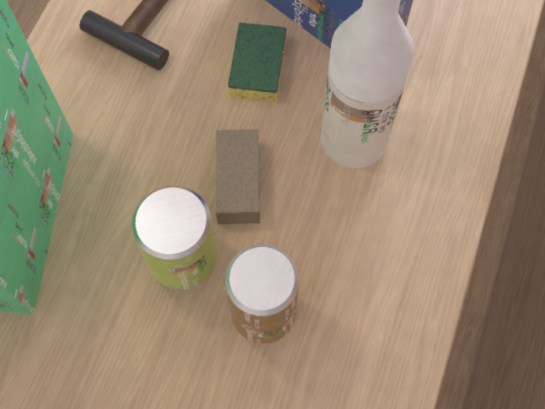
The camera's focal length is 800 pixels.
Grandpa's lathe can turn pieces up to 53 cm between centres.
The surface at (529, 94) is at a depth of 189 cm.
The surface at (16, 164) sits 74 cm from the camera.
